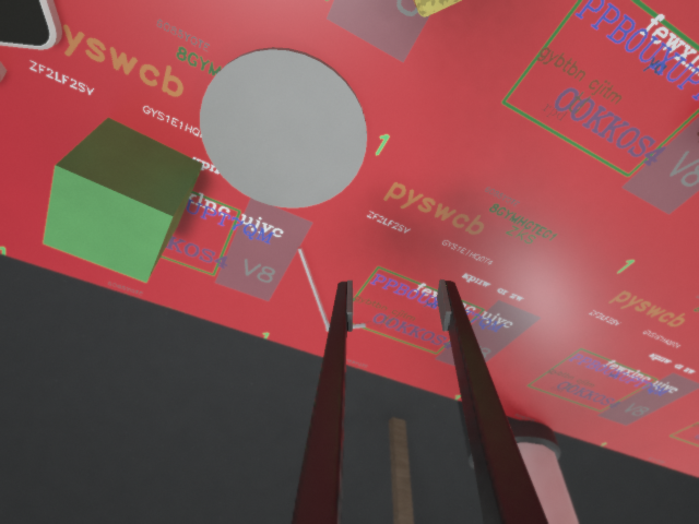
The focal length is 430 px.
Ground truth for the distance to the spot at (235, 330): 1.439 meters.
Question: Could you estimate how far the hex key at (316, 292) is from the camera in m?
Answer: 0.301

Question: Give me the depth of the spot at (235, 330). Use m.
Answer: 1.439

